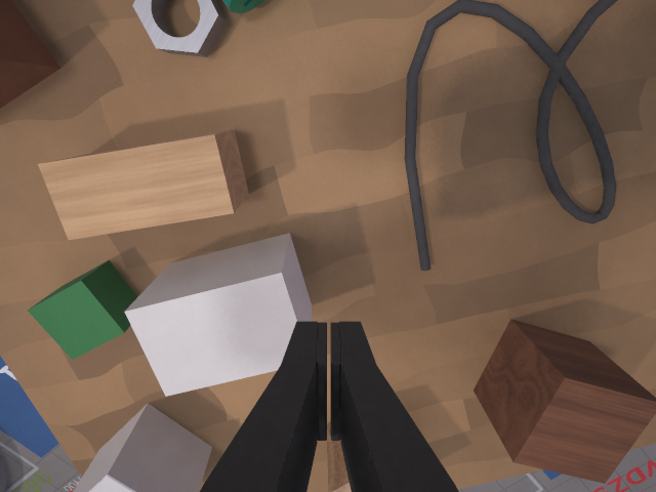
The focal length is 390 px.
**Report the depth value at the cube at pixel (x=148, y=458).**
The cube at pixel (x=148, y=458) sits about 187 millimeters away.

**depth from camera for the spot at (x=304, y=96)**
Estimated at 161 millimeters.

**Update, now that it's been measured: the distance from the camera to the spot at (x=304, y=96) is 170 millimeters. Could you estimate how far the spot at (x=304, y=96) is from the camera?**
According to the information above, 170 millimeters.

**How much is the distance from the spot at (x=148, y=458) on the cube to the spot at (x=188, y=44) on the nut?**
Straight line: 193 millimeters.

